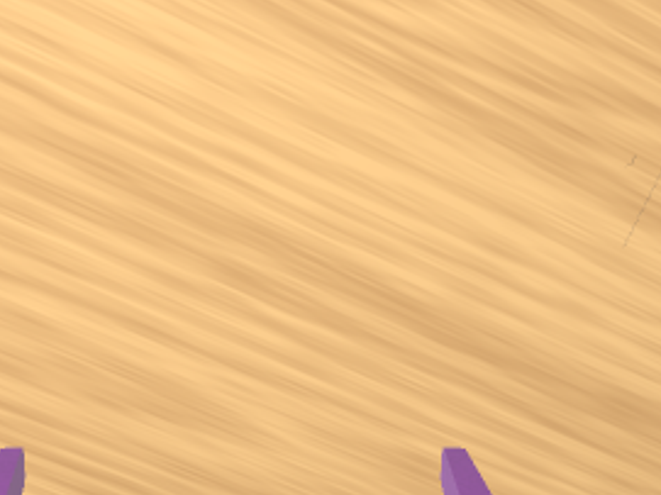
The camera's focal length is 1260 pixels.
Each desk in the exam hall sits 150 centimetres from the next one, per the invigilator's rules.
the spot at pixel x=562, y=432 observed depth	25 centimetres
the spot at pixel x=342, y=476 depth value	24.6 centimetres
